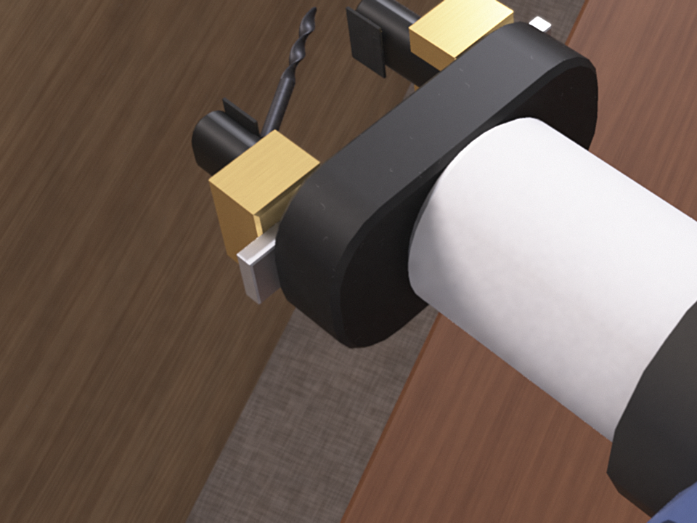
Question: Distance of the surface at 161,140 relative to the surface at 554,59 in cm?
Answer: About 62 cm

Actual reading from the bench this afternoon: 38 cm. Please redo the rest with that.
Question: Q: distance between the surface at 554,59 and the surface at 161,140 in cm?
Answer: 38 cm

